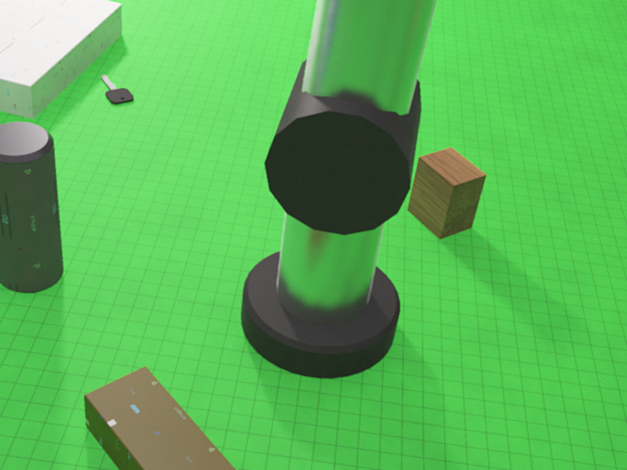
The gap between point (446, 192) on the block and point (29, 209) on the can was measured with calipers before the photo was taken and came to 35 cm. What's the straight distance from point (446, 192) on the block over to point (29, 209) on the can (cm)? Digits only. 35
